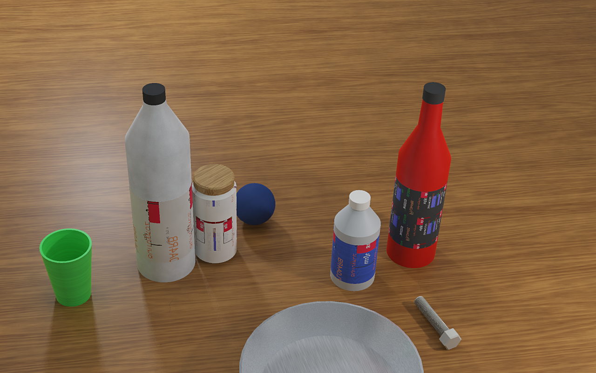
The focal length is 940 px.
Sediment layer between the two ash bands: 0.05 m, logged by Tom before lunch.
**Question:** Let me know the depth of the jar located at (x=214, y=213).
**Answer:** 1.36 m

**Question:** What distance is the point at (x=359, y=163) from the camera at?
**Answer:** 1.64 m

